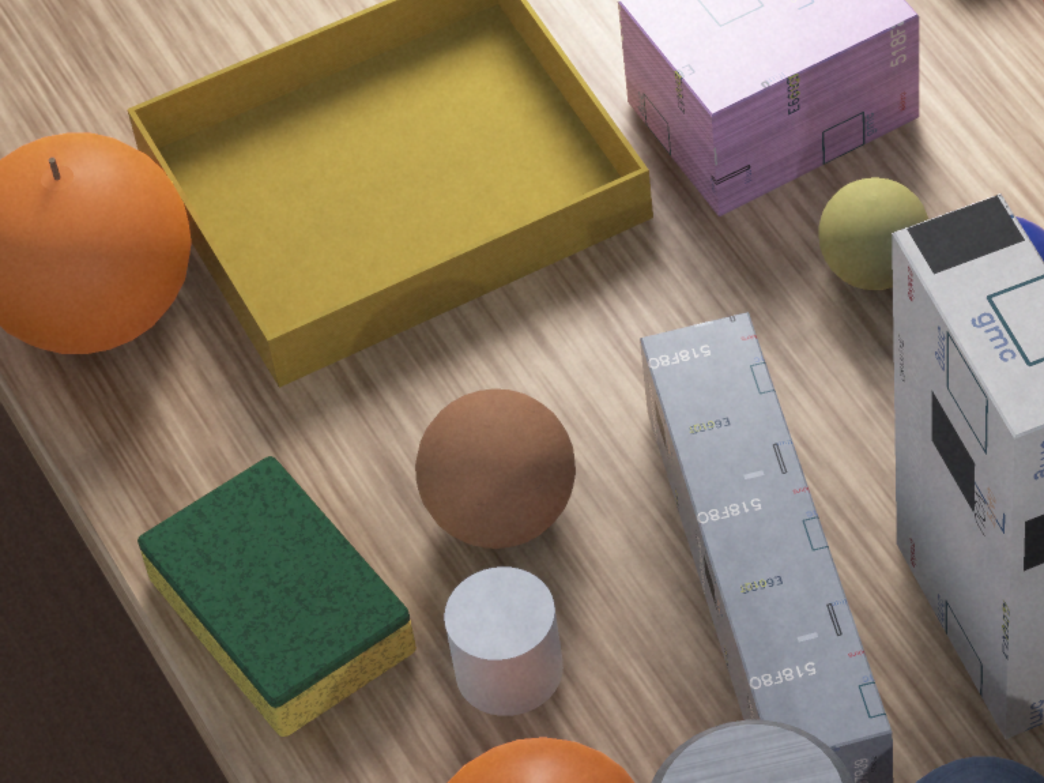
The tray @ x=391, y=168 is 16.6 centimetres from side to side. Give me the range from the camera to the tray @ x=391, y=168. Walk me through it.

Real size ~ 16.6 cm (your figure)
Edge pixels: (197, 250), (582, 76)
Apparent size = sqrt((582 - 197)**2 + (250 - 76)**2) = 422 px
Focal length ~ 3580 px
Distance = focal length * real size / apparent size = 3580 * 16.6 / 422 = 140.8 cm
